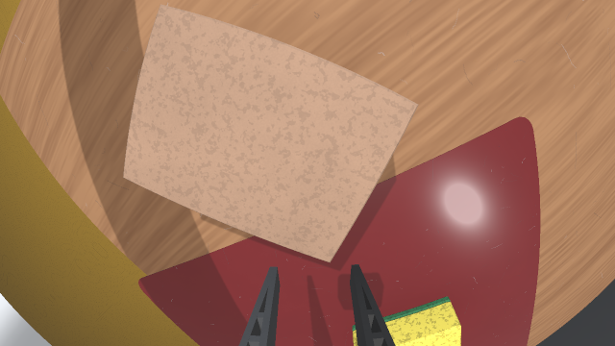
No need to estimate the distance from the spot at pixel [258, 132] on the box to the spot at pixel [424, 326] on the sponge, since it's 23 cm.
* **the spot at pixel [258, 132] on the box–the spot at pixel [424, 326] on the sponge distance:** 23 cm
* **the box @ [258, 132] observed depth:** 11.4 cm
